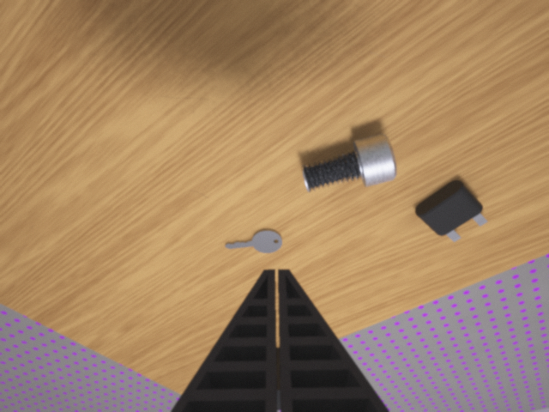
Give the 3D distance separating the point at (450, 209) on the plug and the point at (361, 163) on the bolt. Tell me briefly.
roughly 8.7 cm

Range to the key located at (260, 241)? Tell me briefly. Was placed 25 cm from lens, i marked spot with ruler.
25 cm, as you mentioned.

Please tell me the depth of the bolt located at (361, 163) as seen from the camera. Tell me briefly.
It's 18.7 cm away.

